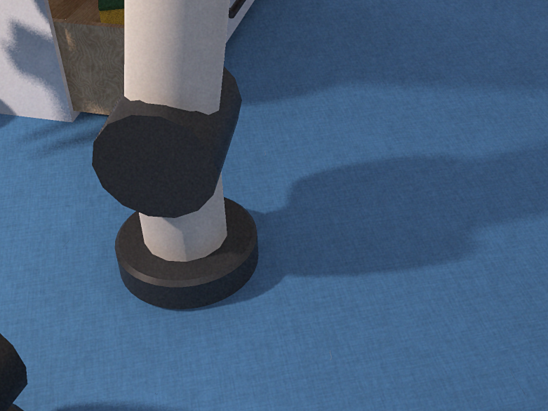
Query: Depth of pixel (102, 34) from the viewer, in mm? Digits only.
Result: 835
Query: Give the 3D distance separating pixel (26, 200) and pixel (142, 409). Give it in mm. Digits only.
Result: 306
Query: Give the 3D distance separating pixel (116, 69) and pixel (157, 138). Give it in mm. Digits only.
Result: 331
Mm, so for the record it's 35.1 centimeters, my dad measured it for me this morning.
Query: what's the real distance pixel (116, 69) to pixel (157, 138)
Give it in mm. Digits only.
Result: 351
